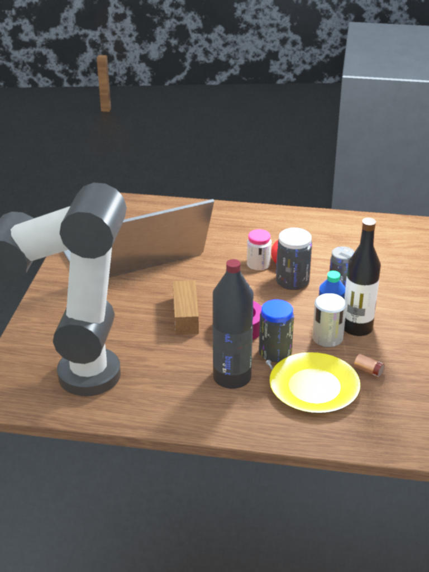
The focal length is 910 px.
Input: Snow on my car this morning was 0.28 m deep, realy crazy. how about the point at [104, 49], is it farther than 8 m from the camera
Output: no
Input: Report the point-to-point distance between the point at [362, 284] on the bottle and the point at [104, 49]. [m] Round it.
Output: Close to 3.7 m.
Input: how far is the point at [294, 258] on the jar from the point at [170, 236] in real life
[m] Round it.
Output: I'd say 0.3 m.
